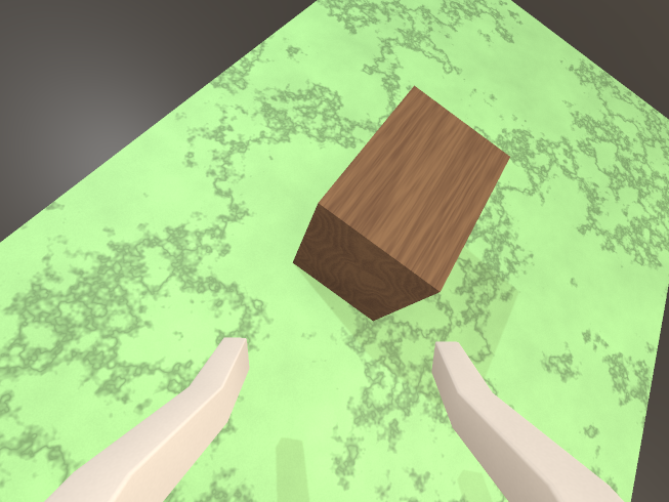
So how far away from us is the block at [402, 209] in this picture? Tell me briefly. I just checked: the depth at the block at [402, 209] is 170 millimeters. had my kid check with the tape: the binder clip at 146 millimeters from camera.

170 millimeters.

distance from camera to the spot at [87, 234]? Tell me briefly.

Depth: 216 millimeters.

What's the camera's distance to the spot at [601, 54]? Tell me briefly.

Depth: 448 millimeters.

